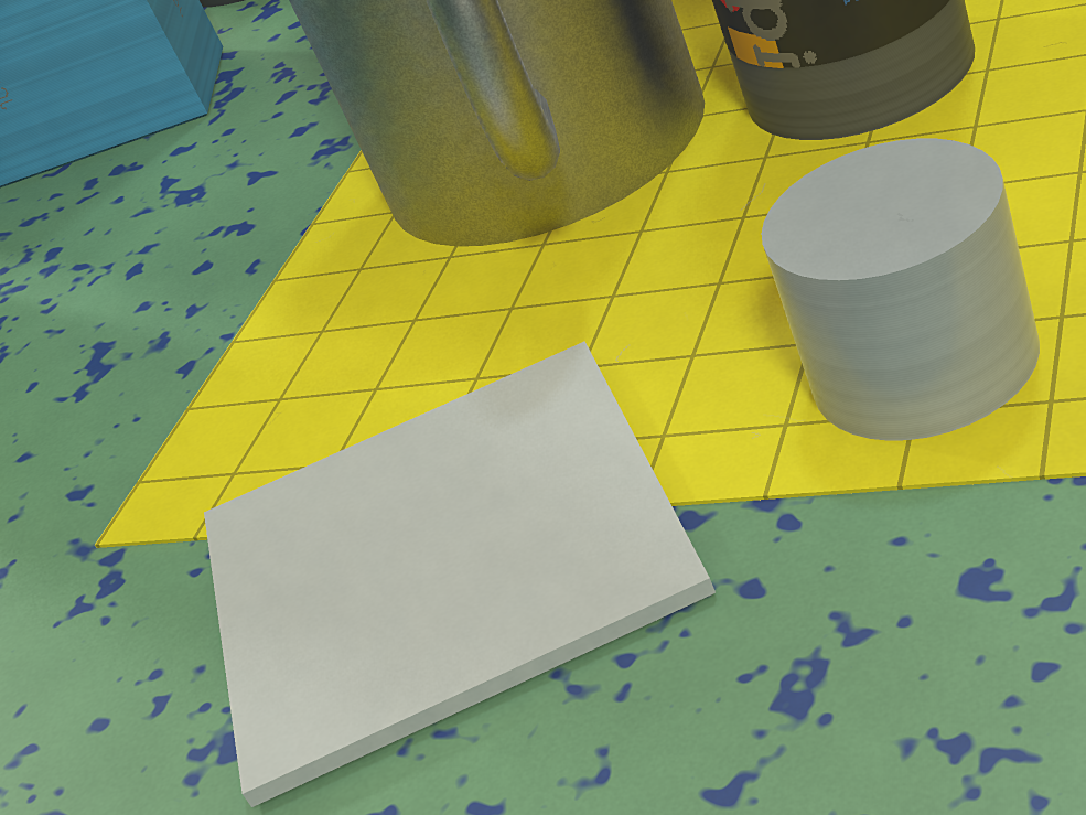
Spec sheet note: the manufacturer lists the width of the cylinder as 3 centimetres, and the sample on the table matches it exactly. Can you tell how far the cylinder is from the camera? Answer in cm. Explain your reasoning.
Real size ≈ 3.0 cm (from the question)
Opposite edges: (791, 327), (1019, 253)
Size in the image = √((1019 - 791)² + (327 - 253)²) = 240 px
Focal length ≈ 1750 px
Distance = focal length × real size / size in the image = 1750 × 3.0 / 240 = 21.9 cm
